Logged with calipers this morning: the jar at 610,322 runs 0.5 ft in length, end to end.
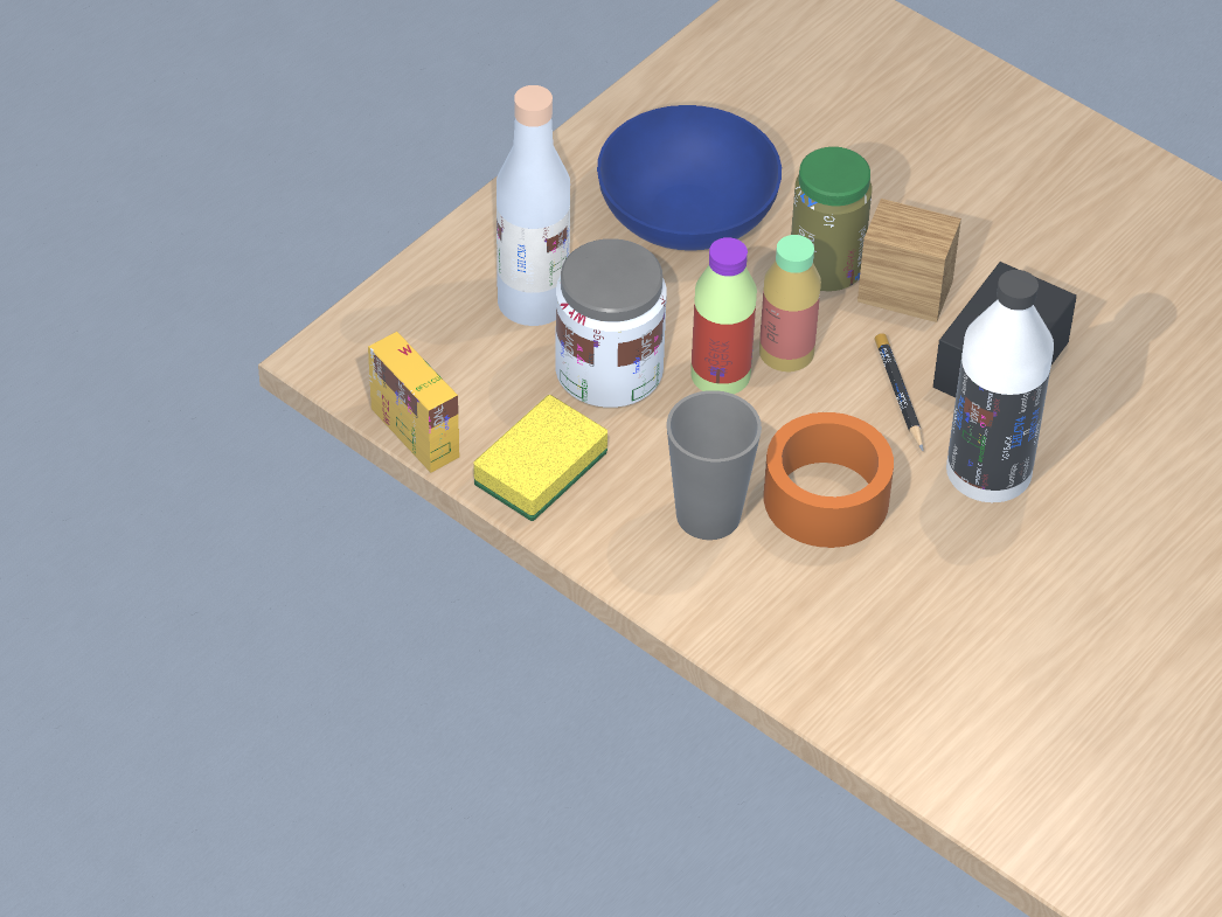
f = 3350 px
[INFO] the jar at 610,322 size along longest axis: 0.5 ft
